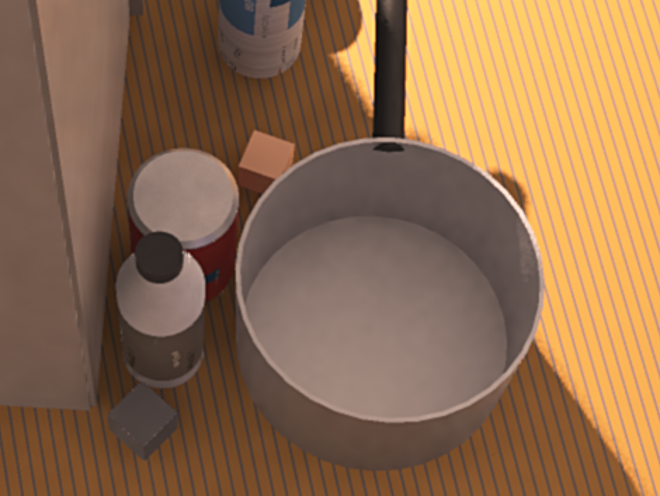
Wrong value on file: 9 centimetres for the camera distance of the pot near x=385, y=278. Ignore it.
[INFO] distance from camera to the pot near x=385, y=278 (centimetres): 128
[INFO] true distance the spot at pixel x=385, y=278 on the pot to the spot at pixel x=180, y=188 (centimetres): 18
